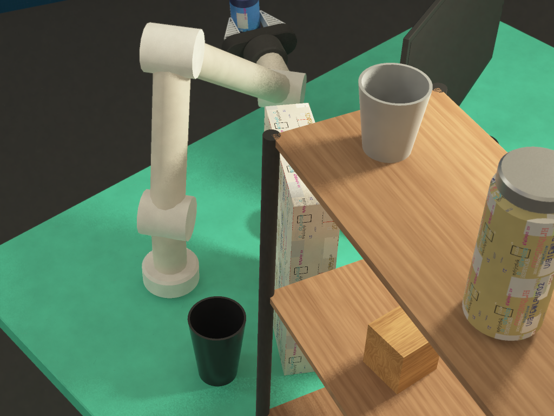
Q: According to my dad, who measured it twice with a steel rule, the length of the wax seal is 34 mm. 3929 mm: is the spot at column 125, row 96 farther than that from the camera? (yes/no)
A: No
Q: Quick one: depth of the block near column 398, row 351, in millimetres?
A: 965 mm
